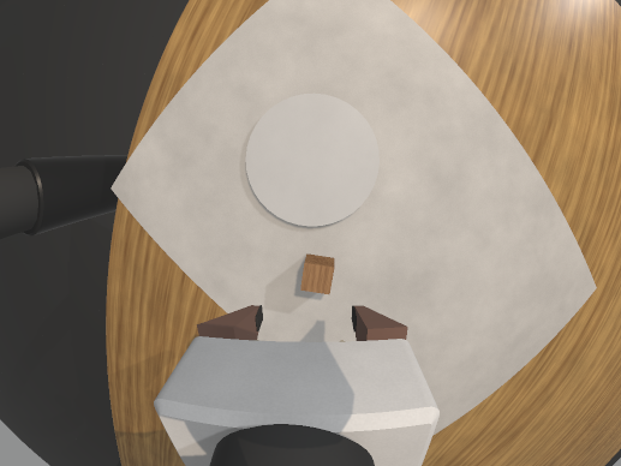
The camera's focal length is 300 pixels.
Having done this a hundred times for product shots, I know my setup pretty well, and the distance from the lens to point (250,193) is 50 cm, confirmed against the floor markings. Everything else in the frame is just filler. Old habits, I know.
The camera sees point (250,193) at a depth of 50 cm.
